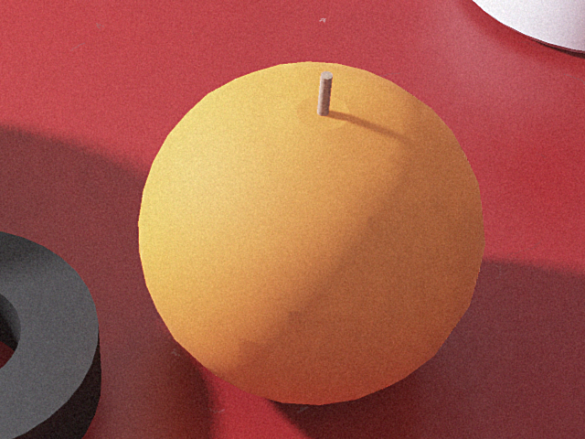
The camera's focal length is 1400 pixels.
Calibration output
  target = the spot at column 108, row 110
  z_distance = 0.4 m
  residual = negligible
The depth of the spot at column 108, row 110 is 0.4 m.
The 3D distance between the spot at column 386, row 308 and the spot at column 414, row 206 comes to 0.02 m.
